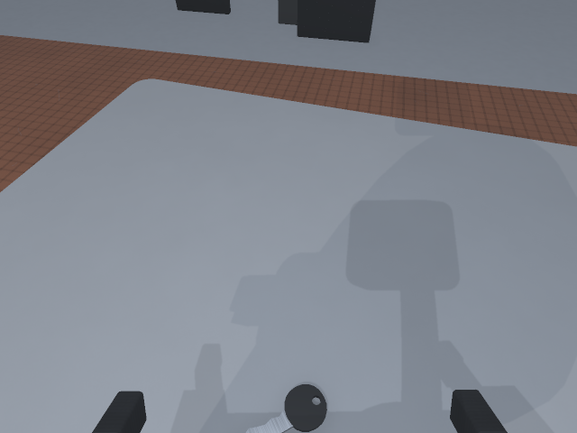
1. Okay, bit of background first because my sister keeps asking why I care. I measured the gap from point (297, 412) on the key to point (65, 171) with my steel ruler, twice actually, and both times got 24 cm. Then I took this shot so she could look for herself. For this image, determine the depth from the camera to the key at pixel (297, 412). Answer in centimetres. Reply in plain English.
Seen from the camera, the key at pixel (297, 412) lies at a depth of 16 cm.
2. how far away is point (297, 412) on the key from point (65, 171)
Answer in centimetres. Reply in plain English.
The Euclidean distance from point (297, 412) on the key to point (65, 171) measures 24 cm.
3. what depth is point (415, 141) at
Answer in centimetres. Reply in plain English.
Measured from the camera, point (415, 141) is 30 cm away.
